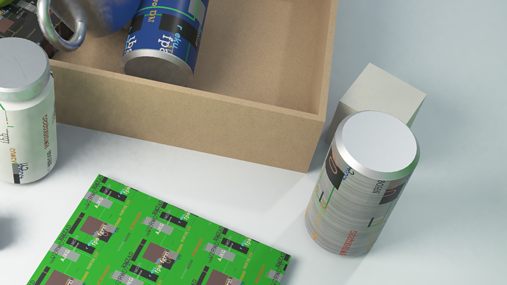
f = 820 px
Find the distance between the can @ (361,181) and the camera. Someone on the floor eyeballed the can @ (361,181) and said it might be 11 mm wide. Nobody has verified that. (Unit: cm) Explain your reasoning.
Real size ≈ 6.4 cm
Opposite edges: (322, 166), (397, 200)
Size in pixels = sqrt((397 - 322)^2 + (200 - 166)^2) = 82 px
Distance = focal length * real size / size in pixels = 820 * 6.4 / 82 = 64.0 cm
